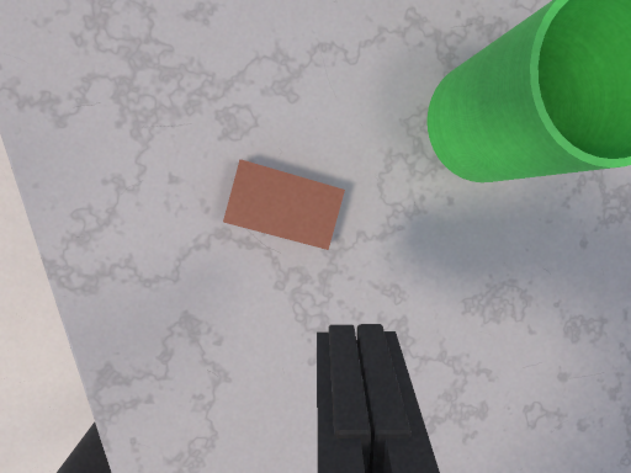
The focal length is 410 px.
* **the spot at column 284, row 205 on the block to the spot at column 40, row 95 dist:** 12.4 cm.
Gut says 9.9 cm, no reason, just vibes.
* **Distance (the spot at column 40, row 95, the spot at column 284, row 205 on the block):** 12.4 cm.
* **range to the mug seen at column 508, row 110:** 15.1 cm.
